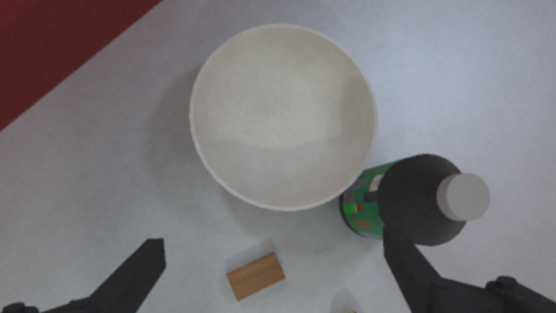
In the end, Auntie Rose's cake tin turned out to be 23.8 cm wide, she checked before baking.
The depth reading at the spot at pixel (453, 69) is 49.9 cm.
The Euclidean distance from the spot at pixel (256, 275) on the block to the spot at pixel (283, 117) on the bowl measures 15 cm.
